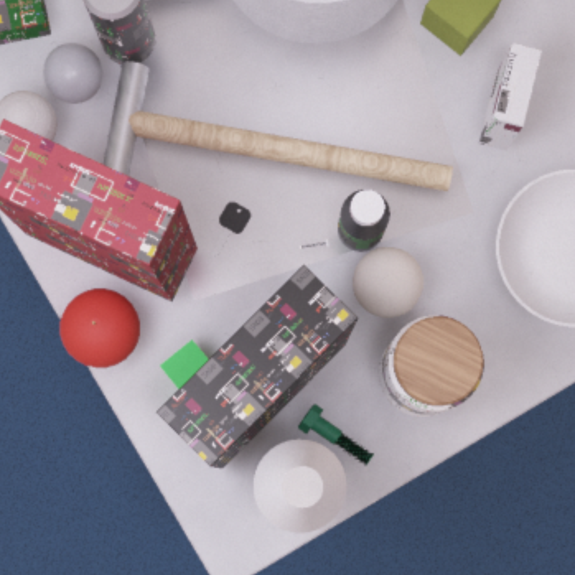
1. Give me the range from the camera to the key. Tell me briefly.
That's 123 centimetres.
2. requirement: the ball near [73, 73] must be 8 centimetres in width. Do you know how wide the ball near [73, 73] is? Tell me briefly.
Just about 6 centimetres.
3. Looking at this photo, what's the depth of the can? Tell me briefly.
Looks like 114 centimetres.
